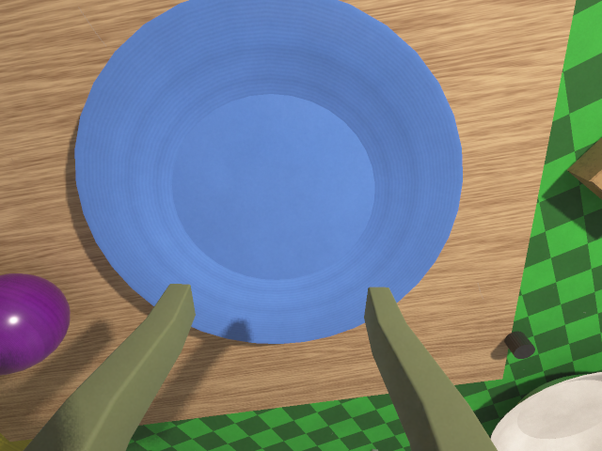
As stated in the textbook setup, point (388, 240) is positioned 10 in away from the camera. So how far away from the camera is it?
10 in

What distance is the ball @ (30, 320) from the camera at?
9 in

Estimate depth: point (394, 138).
9 in

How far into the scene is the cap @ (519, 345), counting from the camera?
12 in

